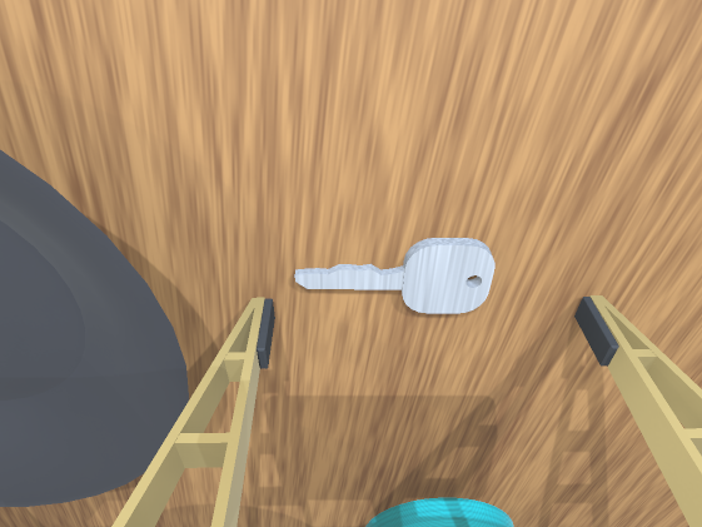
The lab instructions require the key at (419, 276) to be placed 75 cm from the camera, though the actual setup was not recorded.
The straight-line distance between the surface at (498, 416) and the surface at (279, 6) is 14 cm.
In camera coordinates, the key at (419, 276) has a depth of 12 cm.
